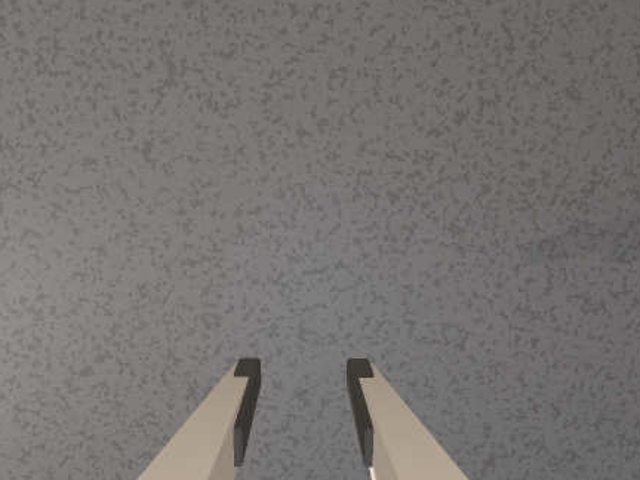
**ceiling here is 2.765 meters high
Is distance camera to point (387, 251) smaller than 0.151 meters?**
no

